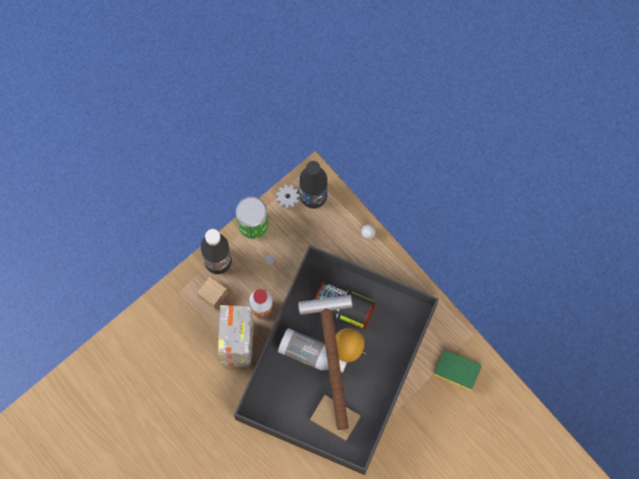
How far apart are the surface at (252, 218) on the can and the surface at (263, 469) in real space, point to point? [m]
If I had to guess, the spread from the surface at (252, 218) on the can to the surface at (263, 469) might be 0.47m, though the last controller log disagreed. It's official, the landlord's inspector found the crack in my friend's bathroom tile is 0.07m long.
0.53
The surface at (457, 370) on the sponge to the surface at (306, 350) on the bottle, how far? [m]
0.33
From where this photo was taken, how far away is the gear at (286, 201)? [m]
4.69
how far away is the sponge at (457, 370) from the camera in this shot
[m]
4.6
